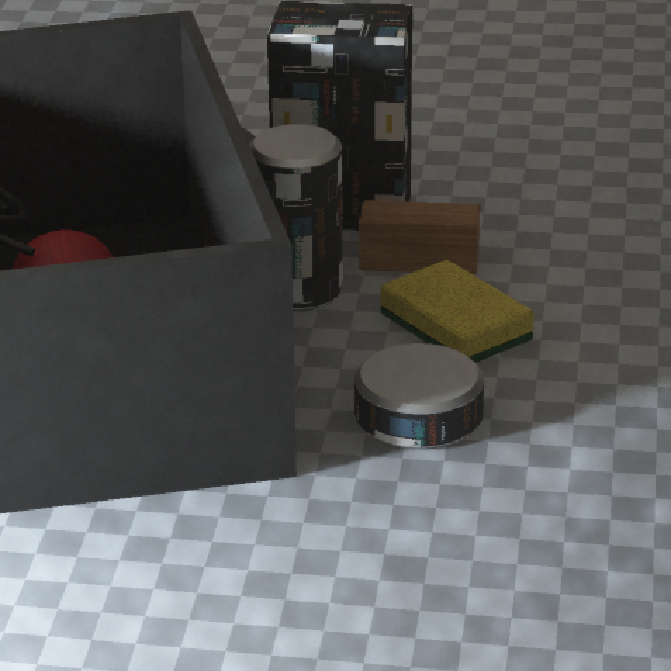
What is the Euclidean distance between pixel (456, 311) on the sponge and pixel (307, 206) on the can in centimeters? 13 centimetres
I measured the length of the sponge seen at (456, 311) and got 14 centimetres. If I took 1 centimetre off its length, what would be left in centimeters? 13 centimetres
